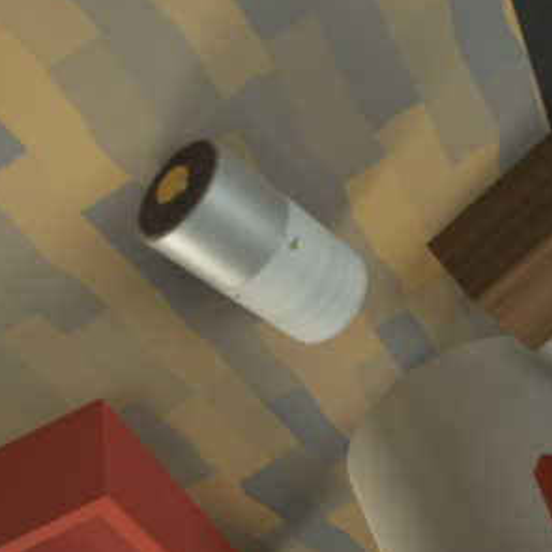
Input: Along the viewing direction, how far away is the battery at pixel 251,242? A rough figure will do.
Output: About 0.13 m.
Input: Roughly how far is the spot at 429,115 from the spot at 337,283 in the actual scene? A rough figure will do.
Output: About 0.05 m.
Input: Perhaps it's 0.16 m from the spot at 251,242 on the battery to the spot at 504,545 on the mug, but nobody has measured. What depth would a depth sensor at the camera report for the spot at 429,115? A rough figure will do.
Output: About 0.15 m.
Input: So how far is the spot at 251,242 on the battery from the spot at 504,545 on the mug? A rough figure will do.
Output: About 0.1 m.
